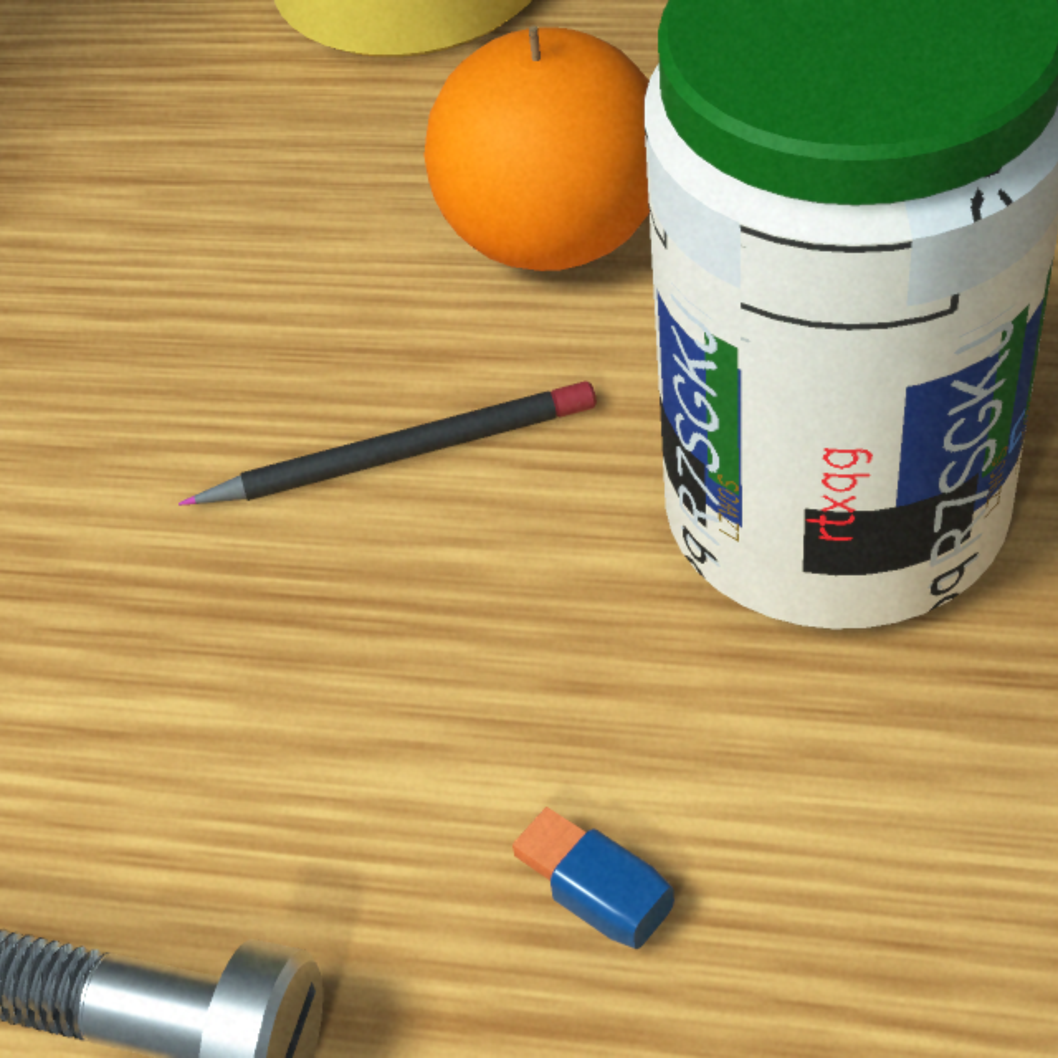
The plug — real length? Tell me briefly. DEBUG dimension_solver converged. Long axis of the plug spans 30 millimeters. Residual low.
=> 30 millimeters end to end.
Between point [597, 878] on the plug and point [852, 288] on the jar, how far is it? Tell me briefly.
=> 115 millimeters
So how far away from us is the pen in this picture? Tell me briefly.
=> That's 428 millimeters.
